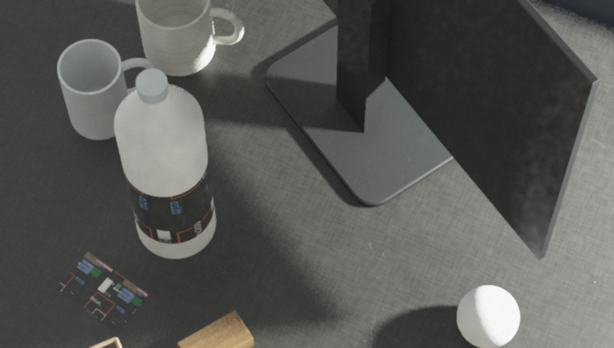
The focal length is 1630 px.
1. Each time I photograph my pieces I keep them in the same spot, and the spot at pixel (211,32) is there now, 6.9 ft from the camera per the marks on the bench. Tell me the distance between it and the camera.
6.9 ft
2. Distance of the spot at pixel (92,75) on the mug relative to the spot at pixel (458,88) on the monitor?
1.7 ft
